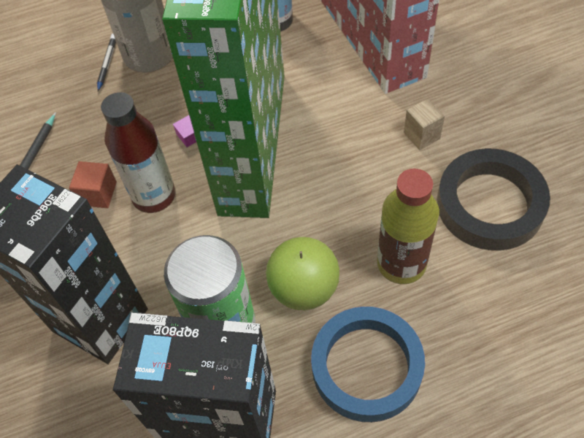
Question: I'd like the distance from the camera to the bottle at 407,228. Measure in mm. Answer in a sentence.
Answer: Relative to the camera, the bottle at 407,228 sits at a depth of 620 mm.

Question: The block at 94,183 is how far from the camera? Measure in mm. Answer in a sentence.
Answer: The block at 94,183 is at a depth of 748 mm.

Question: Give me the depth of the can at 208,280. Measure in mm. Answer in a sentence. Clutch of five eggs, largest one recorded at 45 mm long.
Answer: The depth of the can at 208,280 is 586 mm.

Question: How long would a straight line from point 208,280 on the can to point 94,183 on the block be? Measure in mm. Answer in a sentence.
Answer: The straight-line distance between point 208,280 on the can and point 94,183 on the block is 230 mm.

